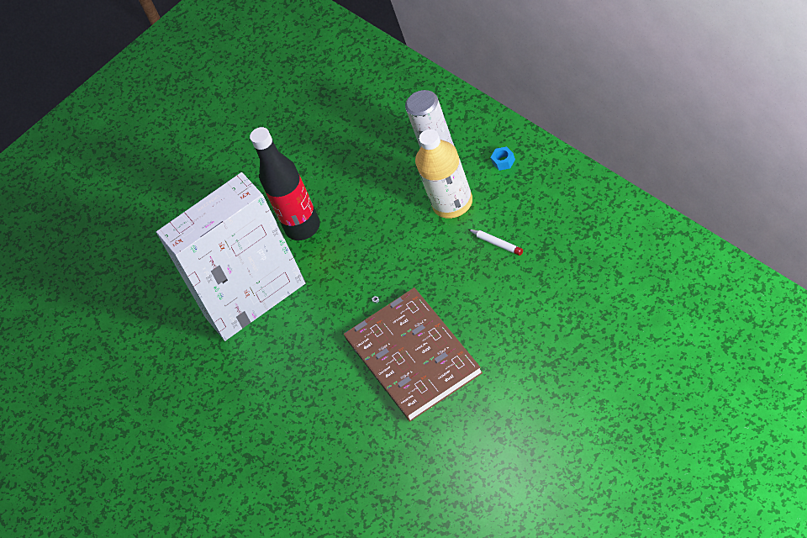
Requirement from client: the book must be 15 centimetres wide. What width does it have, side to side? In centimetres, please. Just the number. 13
